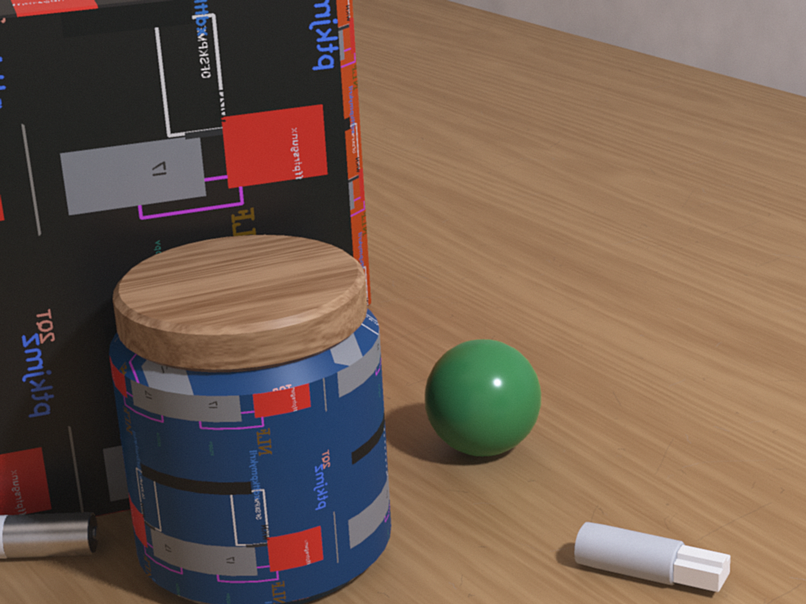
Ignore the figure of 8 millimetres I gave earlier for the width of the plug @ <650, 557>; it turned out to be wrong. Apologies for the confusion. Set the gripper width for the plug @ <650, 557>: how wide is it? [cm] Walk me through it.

Distance ≈ 49.8 cm
Opposite edges: (647, 578), (657, 536)
Apparent span = √((657 − 647)² + (578 − 536)²) = 43 px
Focal length ≈ 1580 px
Real span = distance × apparent span ÷ focal length = 49.8 × 43 ÷ 1580 = 1.4 cm
